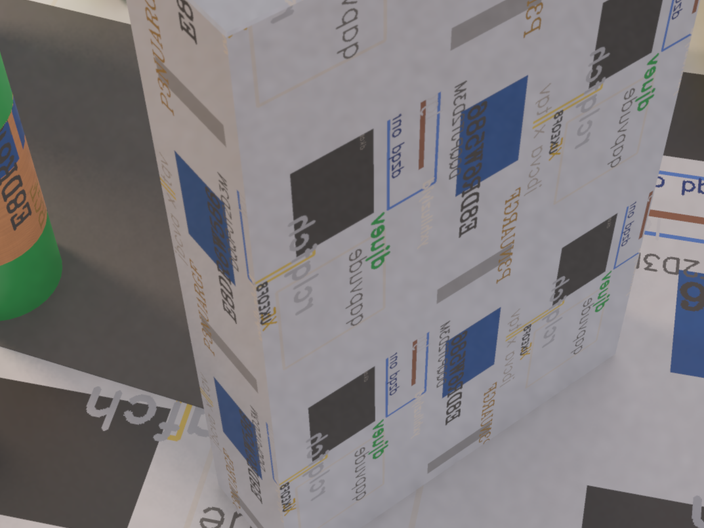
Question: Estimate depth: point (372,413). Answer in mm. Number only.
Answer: 509

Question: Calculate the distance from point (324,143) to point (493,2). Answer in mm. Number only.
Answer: 65

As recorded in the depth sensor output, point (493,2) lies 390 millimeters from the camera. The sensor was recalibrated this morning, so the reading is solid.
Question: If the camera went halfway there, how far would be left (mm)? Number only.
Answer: 195

